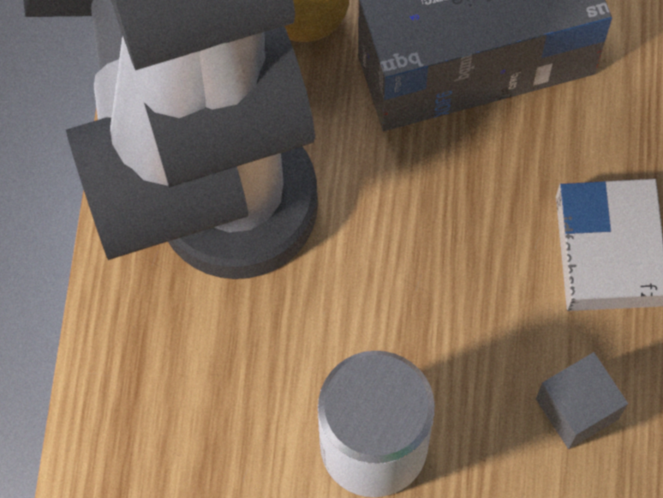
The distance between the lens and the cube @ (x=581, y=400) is 1162 mm.
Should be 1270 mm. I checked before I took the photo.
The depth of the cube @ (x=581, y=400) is 1270 mm.
